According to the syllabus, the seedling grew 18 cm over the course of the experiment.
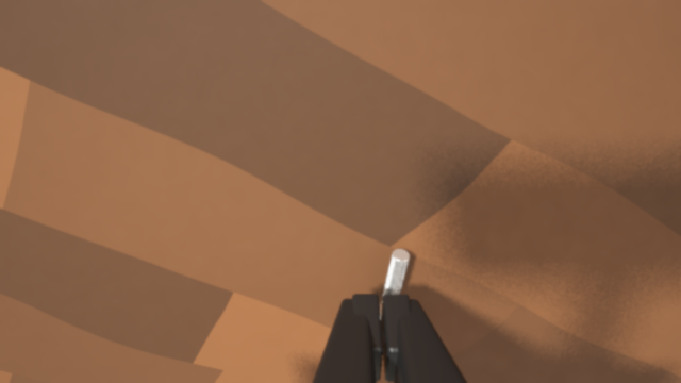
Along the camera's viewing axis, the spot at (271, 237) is 12 cm out.
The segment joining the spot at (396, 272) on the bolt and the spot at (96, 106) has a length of 9 cm.
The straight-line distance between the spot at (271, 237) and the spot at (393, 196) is 4 cm.
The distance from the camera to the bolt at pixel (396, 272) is 12 cm.
